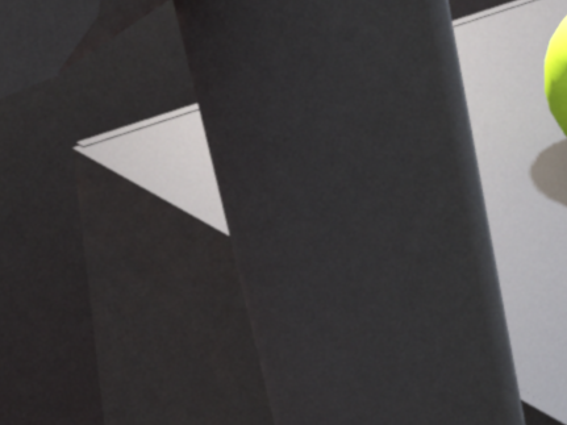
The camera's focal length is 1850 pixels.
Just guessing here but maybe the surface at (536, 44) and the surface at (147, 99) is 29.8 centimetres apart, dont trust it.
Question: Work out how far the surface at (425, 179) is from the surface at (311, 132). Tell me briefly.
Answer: Approximately 3 centimetres.

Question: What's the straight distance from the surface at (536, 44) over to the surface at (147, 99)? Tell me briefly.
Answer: 26.5 centimetres or so.

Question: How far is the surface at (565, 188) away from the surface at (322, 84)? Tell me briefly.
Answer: roughly 28.9 centimetres

